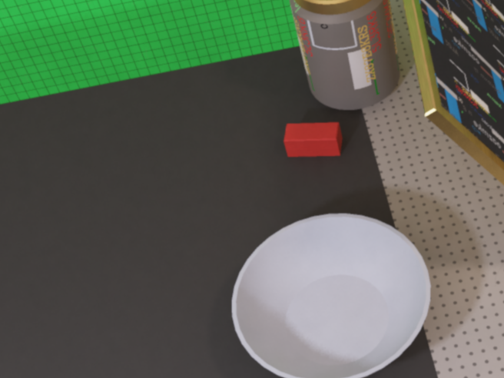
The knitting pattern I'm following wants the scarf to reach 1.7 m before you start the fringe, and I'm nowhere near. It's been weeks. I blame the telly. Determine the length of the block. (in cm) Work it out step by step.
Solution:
Depth ≈ 83.9 cm
Edge pixels: (284, 140), (341, 138)
Size in the image = √((341 − 284)² + (140 − 138)²) = 57 px
Focal length ≈ 1010 px
Physical size = depth × size in the image ÷ focal length = 83.9 × 57 ÷ 1010 = 4.7 cm
